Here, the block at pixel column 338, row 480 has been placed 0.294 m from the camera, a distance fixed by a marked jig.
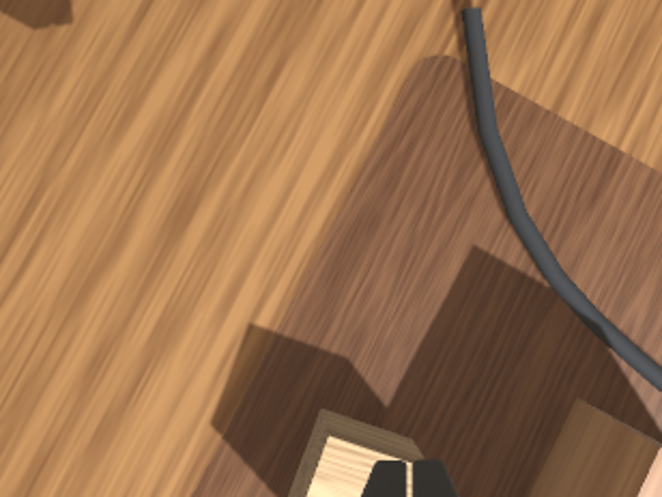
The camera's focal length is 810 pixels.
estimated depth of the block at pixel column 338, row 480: 0.294 m
